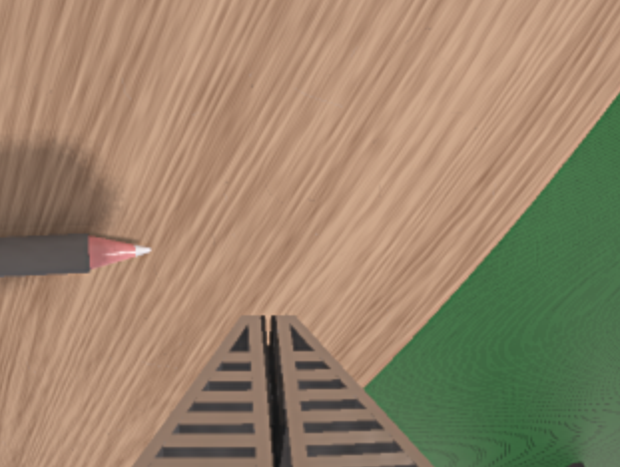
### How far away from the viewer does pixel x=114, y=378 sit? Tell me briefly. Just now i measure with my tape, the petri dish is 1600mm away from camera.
In camera coordinates, pixel x=114, y=378 has a depth of 295mm.

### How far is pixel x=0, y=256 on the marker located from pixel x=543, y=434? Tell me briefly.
The segment joining pixel x=0, y=256 on the marker and pixel x=543, y=434 has a length of 2597mm.

